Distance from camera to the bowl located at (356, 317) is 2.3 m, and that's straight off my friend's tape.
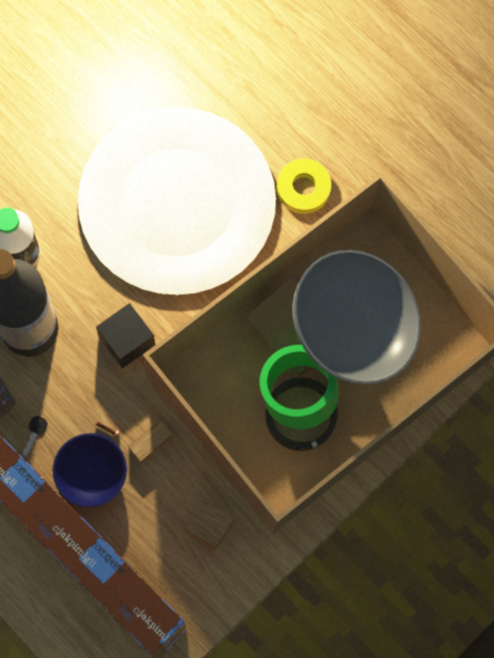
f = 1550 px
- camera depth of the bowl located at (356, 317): 2.3 m
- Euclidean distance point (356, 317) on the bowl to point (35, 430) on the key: 0.5 m
